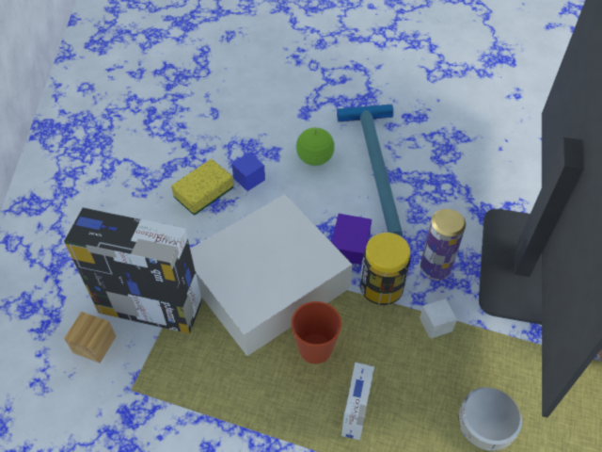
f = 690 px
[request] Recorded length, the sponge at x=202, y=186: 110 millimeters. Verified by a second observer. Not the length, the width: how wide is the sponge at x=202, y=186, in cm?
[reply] 7.6
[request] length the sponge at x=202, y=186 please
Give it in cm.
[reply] 11
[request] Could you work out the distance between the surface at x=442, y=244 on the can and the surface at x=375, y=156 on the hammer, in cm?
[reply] 30.8
